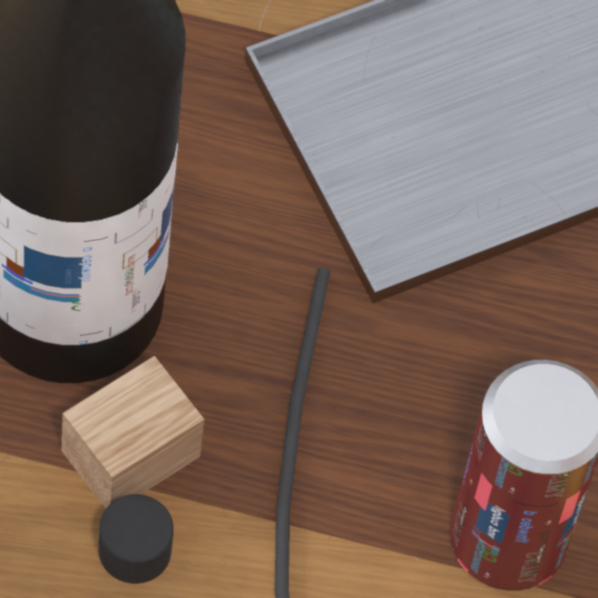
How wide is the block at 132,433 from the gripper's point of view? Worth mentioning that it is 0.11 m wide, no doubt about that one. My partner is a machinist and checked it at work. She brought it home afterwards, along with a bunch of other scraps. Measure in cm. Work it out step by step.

Physical size = 11.0 cm (given)
So the width is 11.0 cm.
